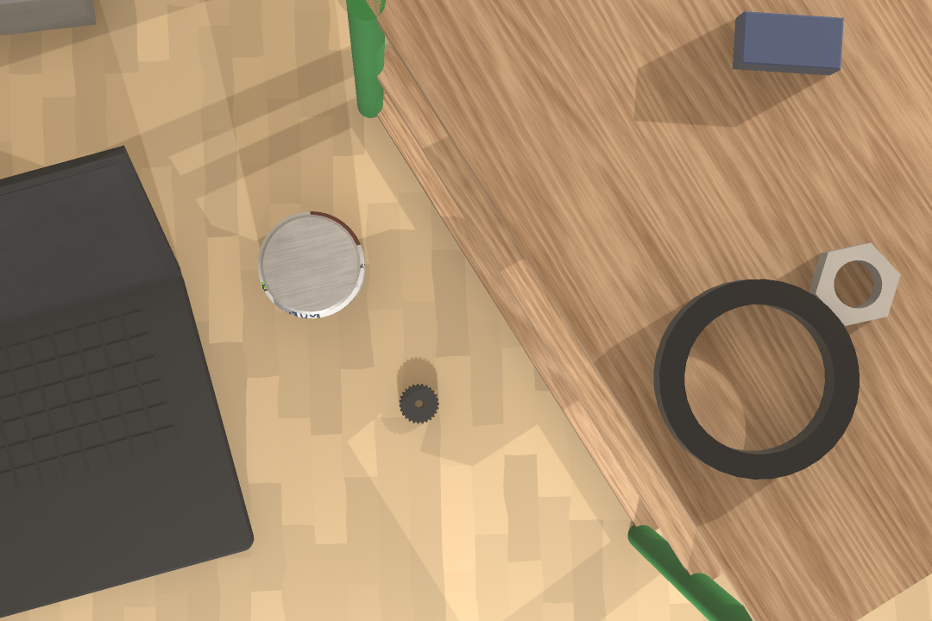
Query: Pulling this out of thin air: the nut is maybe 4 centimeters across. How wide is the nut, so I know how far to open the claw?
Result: That'd be about 5 centimeters.
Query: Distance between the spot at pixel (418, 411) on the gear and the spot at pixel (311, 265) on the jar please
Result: approx 19 centimeters
